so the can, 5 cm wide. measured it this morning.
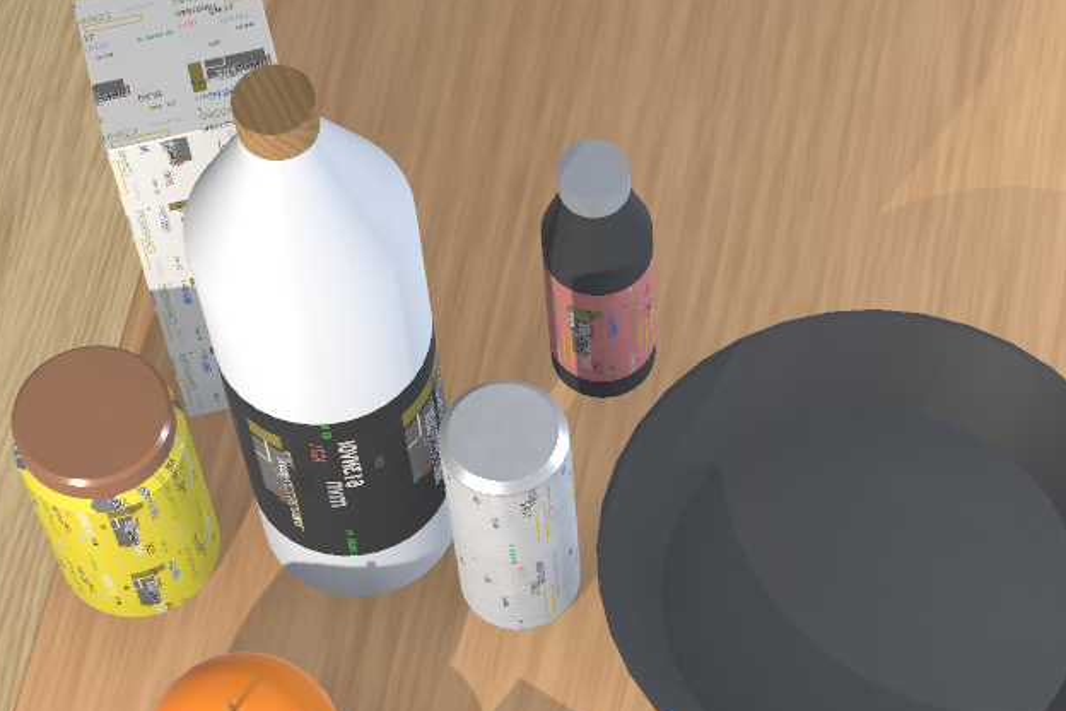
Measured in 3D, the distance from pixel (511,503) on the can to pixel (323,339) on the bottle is 11.7 cm.
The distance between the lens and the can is 122.8 cm.
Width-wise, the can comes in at 5 cm.
